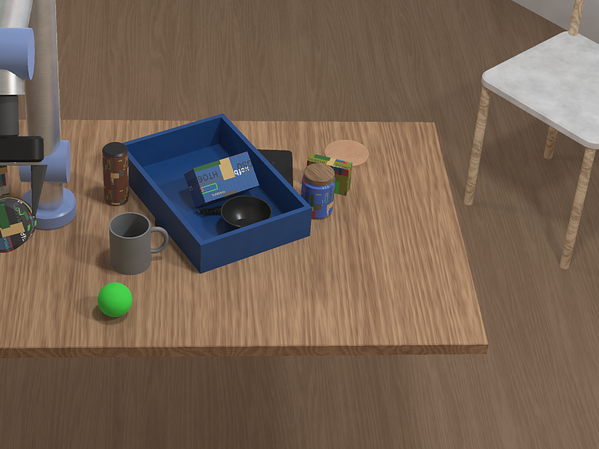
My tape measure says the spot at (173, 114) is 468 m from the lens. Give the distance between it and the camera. It looks closer to 468 cm, so I'd double-check that 468 m.
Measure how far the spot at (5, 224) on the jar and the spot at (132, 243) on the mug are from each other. Close to 49 cm.
